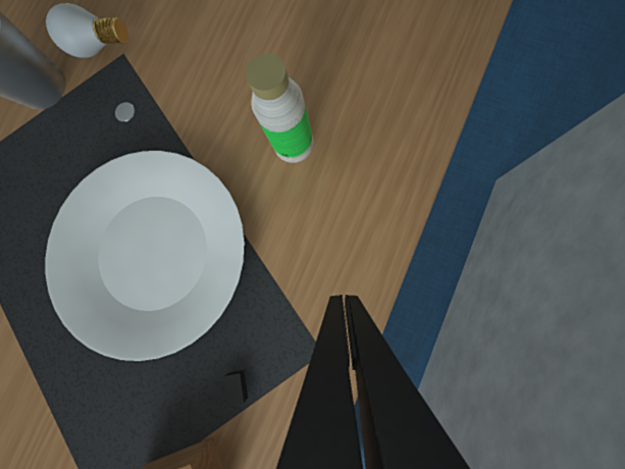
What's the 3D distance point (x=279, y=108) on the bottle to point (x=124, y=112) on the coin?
24.2cm
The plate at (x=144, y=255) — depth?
35.1cm
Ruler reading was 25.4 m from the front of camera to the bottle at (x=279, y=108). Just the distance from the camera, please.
Roughly 25.4cm. The 25.4 m figure must have the wrong number or unit.
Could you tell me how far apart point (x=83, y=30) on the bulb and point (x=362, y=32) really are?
31.7cm
